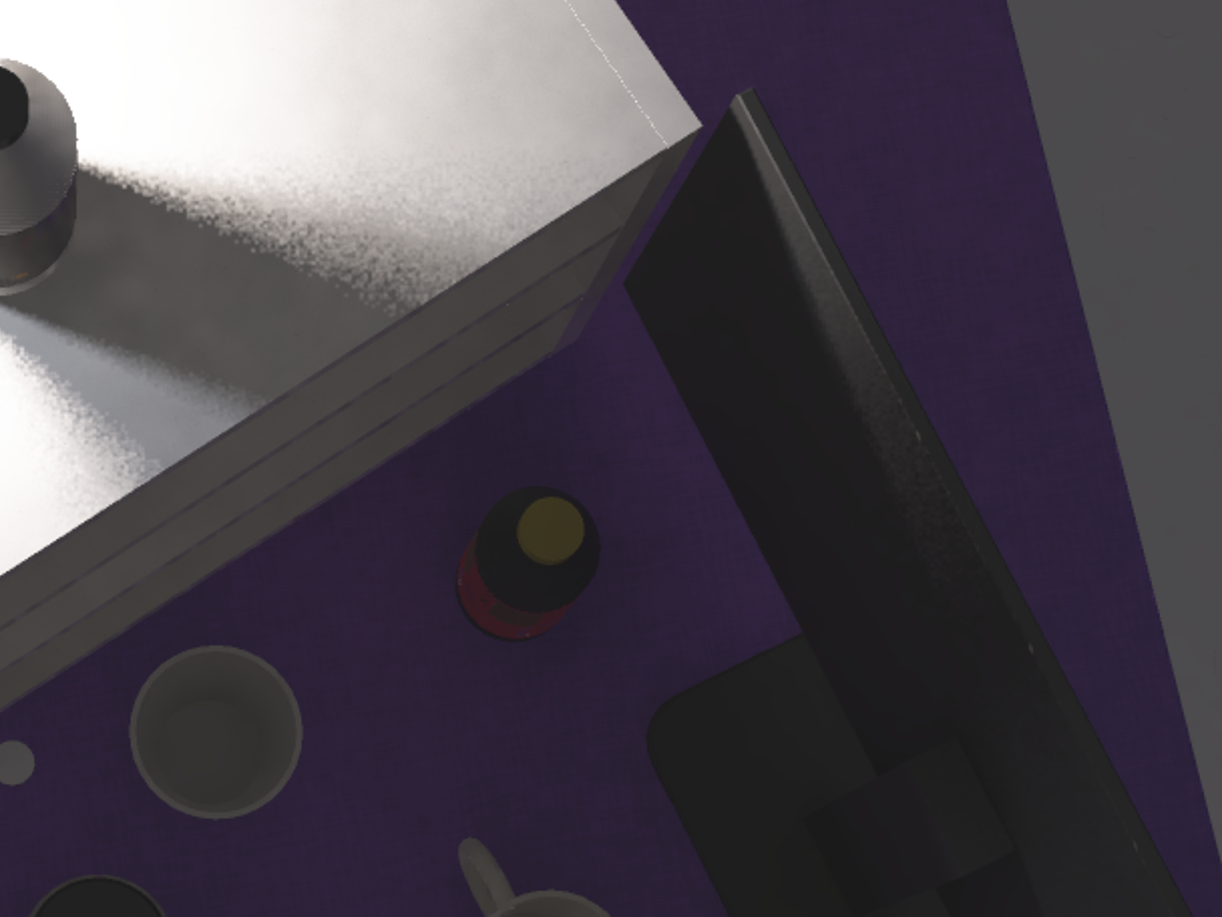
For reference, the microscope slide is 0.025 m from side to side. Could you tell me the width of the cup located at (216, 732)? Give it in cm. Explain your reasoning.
Depth ≈ 209.9 cm
Endpoints: (131, 731), (302, 731)
Size in the image = 302 - 131 = 171 px
Focal length ≈ 4330 px
True size = depth * size in the image / focal length = 209.9 * 171 / 4330 = 8.3 cm
